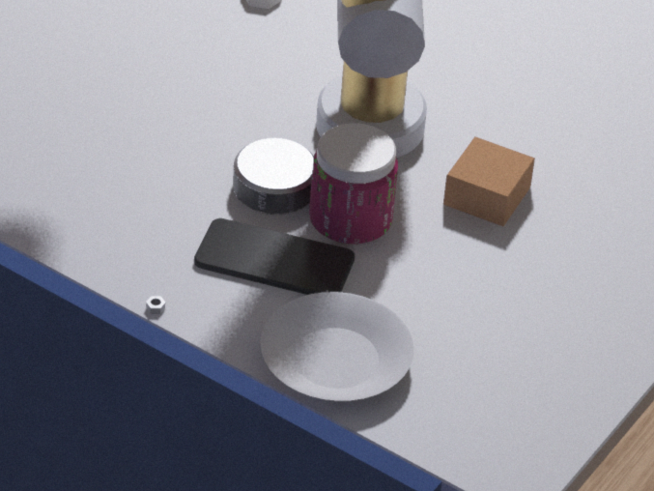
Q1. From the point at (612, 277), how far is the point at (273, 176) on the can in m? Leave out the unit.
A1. 0.35

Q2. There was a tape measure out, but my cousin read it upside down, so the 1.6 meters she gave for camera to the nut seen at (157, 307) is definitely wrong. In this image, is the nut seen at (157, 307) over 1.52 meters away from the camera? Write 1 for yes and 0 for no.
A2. 1

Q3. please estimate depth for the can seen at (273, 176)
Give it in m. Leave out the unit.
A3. 2.53

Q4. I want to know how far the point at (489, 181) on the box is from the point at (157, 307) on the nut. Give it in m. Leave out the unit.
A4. 0.37

